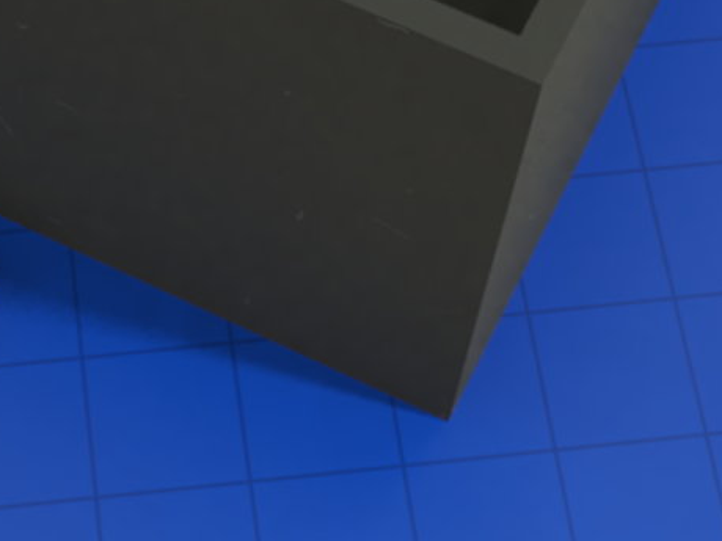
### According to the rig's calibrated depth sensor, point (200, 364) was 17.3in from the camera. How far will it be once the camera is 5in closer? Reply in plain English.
It works out to 12.3in.

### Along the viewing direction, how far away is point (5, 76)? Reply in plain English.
The camera sees point (5, 76) at a depth of 15.7in.

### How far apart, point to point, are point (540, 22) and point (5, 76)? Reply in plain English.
The Euclidean distance from point (540, 22) to point (5, 76) measures 4.4in.

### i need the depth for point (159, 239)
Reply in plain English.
Measured from the camera, point (159, 239) is 16.8in away.

